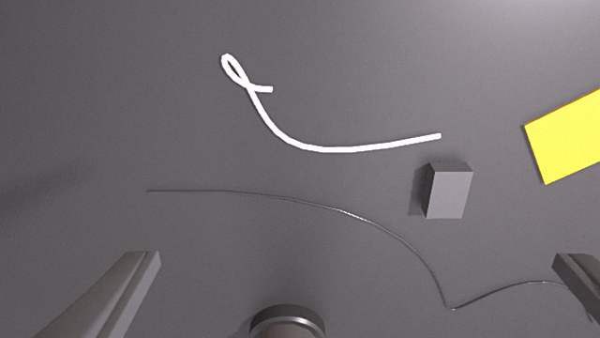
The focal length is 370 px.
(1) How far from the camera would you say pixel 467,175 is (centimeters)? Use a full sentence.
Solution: Pixel 467,175 is at a depth of 31.8 centimetres.
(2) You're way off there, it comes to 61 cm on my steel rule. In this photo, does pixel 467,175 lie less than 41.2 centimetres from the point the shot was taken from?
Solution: no
